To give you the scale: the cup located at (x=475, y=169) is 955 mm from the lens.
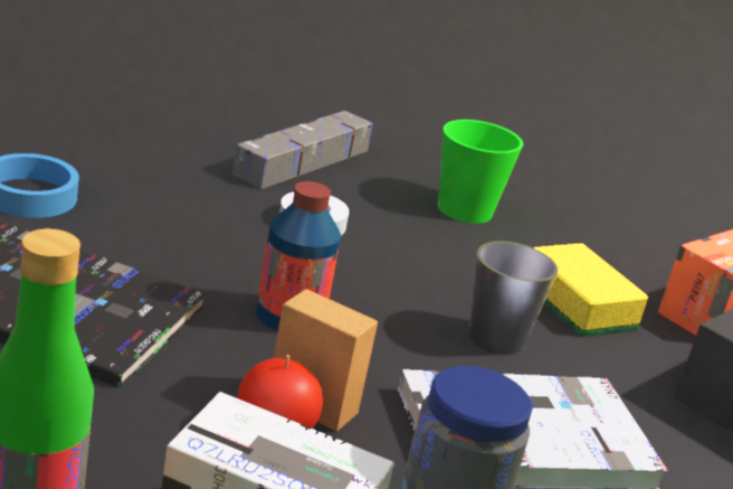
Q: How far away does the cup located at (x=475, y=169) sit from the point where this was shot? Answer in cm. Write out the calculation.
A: Depth ≈ 95.5 cm, as given
No estimate is needed, so the answer is 95.5 cm.
